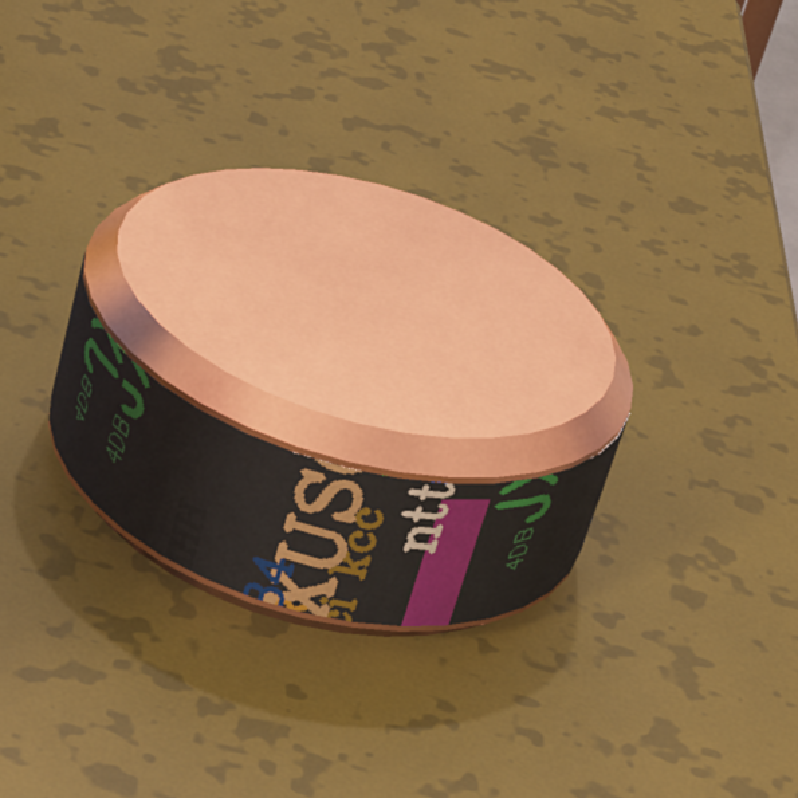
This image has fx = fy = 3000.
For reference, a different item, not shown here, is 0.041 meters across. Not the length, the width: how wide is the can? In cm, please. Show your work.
Distance from the camera ≈ 44.2 cm
Edges: (69, 324), (603, 484)
Apparent size = √((603 − 69)² + (484 − 324)²) = 557 px
True size = distance from the camera × apparent size ÷ focal length = 44.2 × 557 ÷ 3000 = 8.2 cm
